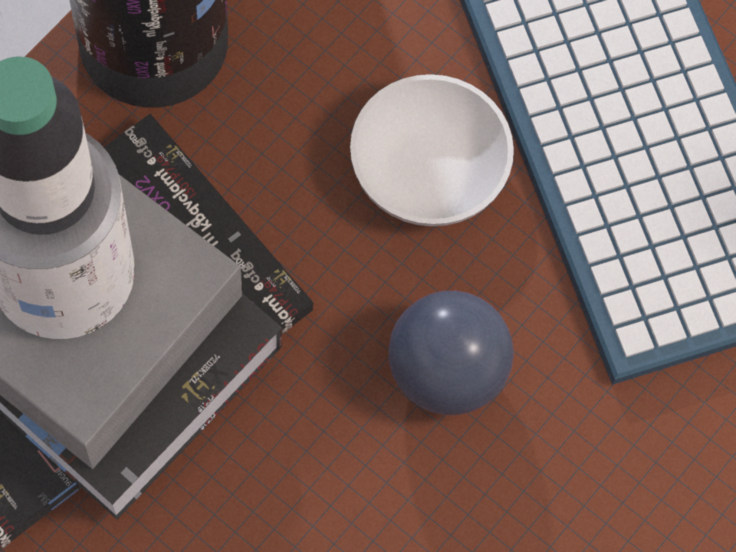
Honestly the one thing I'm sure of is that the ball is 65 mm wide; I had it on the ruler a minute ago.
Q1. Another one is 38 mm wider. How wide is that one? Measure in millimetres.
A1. 103 mm

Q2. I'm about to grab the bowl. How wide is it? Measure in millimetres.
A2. 89 mm

